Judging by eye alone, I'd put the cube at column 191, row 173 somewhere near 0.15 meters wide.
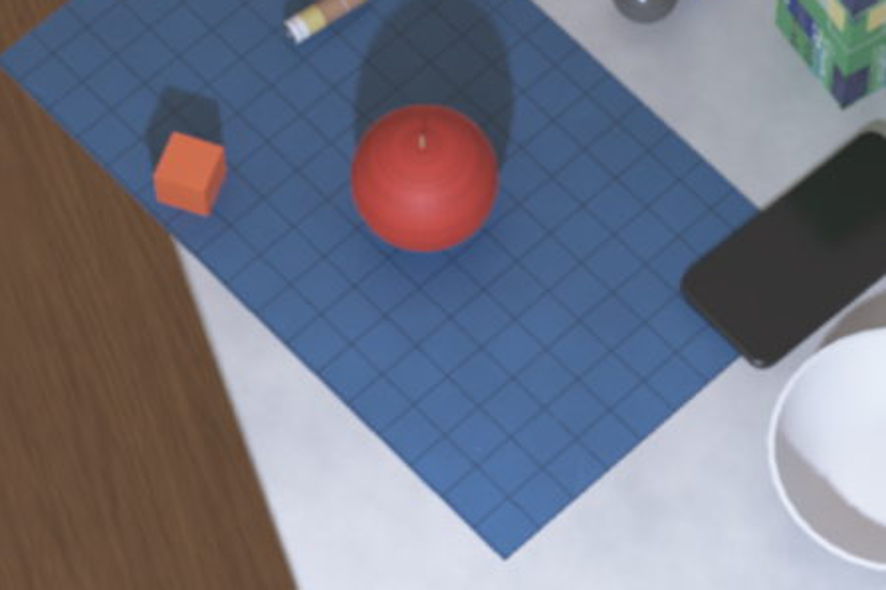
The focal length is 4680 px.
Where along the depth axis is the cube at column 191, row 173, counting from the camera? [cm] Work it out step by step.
Real size ≈ 3.7 cm
Edge pixels: (158, 163), (220, 184)
Size in the image = √((220 - 158)² + (184 - 163)²) = 65 px
Distance = focal length · real size / size in the image = 4680 · 3.7 / 65 = 266.4 cm
